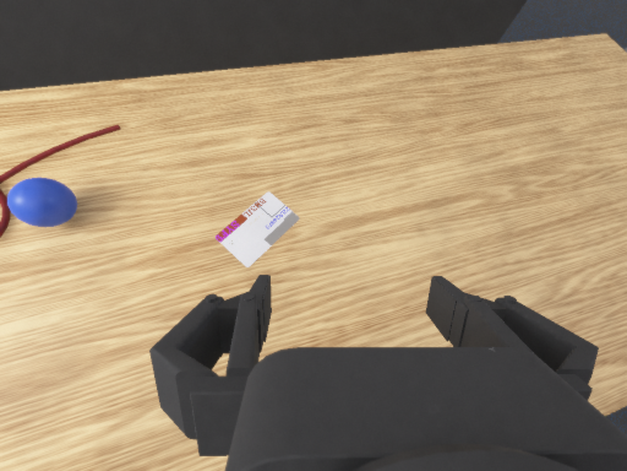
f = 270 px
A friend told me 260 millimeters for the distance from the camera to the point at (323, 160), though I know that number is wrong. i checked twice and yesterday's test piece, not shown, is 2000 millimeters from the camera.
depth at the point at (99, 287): 270 millimeters
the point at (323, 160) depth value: 363 millimeters
